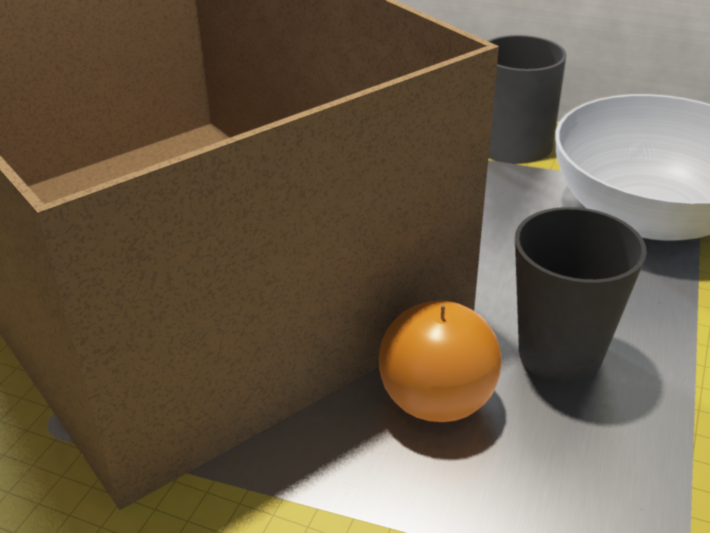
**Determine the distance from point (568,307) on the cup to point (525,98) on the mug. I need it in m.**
0.313 m.

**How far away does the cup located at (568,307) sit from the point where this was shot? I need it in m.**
0.572 m.

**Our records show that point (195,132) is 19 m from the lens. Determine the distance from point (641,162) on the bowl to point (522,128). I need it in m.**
0.116 m.

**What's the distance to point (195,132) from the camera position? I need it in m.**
It looks closer to 0.919 m, so I'd double-check that 19 m.

